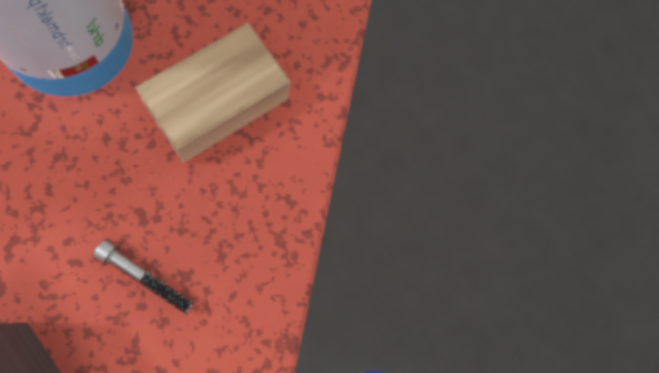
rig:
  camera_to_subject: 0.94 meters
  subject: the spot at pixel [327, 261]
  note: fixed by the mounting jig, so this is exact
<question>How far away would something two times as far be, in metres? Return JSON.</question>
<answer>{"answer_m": 1.88}</answer>
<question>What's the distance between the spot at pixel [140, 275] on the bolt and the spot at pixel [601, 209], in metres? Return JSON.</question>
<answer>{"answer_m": 1.15}</answer>
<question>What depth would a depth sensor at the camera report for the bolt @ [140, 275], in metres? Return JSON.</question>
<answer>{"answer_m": 0.14}</answer>
